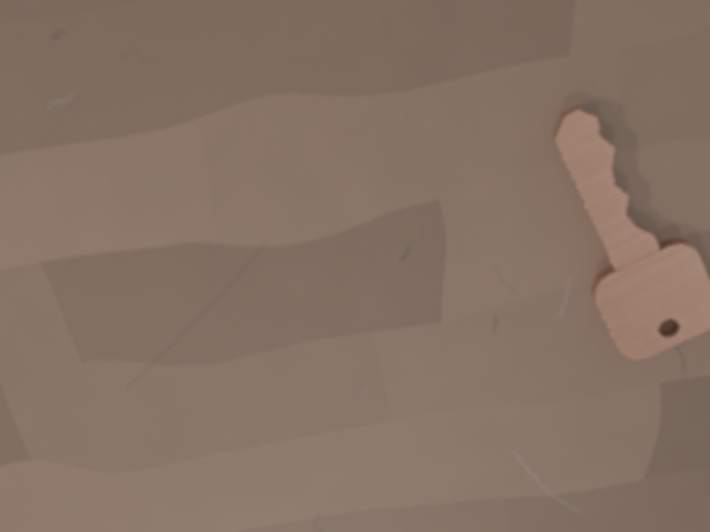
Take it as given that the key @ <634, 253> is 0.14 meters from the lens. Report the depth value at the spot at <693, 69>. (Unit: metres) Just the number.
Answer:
0.132
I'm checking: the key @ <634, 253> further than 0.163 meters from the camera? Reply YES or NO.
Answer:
NO
